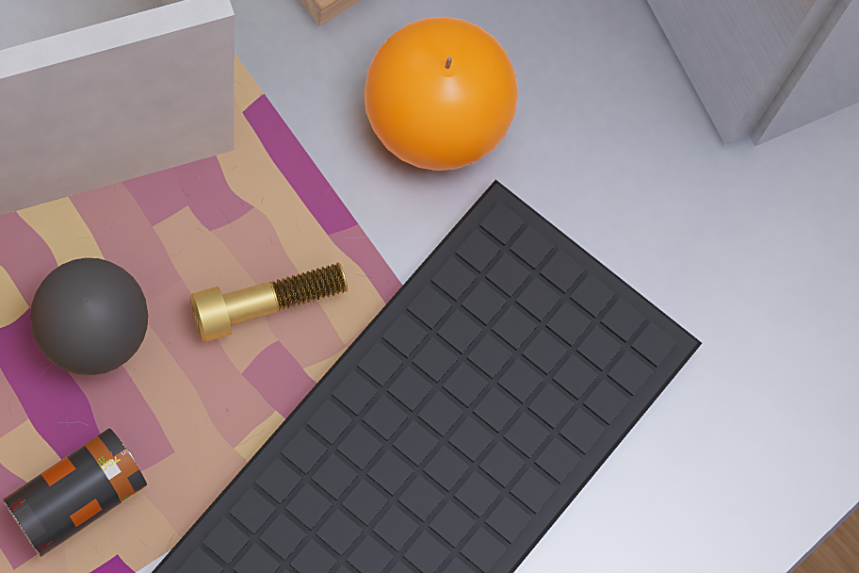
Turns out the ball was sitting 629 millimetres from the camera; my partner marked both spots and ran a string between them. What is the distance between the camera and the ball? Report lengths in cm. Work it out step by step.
Depth: about 62.9 cm, as given
So the depth is 62.9 cm.
